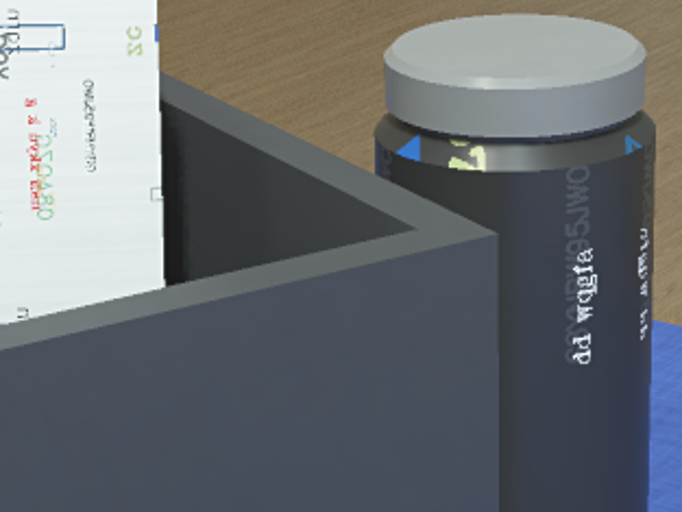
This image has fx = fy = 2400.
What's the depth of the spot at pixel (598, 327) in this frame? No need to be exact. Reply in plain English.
55 centimetres from the camera.

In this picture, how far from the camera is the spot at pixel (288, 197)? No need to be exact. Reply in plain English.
Roughly 50 centimetres from the viewpoint.

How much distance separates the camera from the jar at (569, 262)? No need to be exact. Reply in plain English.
The depth is 54 centimetres.

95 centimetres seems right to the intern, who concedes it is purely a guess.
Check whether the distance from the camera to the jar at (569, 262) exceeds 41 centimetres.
Yep

